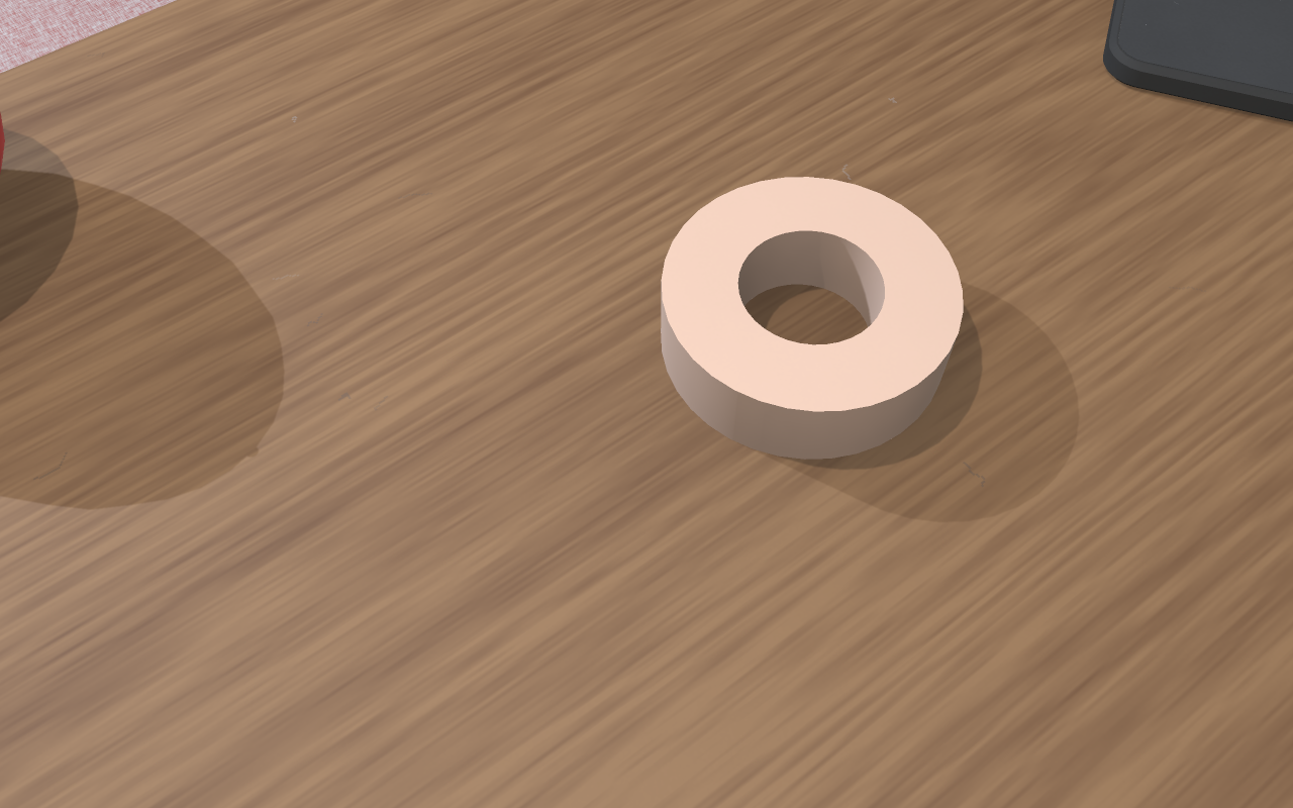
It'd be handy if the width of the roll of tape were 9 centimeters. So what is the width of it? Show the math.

Depth ≈ 24.3 cm
Edge pixels: (661, 318), (961, 318)
Span in the image = 961 - 661 = 300 px
Focal length ≈ 1140 px
Actual span = depth · span in the image / focal length = 24.3 · 300 / 1140 = 6.4 cm
